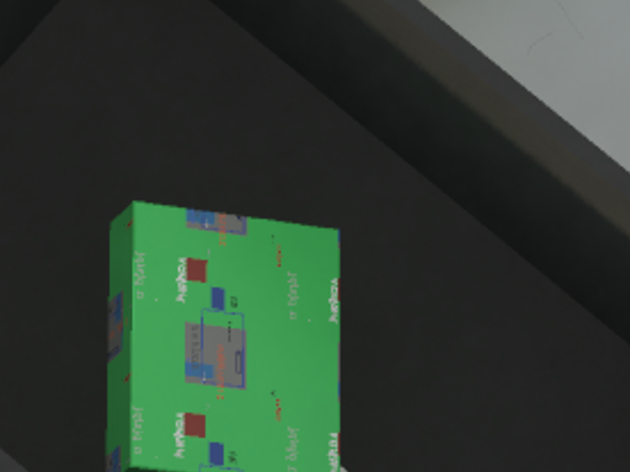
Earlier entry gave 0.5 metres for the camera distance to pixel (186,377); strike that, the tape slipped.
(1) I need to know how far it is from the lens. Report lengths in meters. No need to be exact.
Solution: Maybe 2.5 metres.
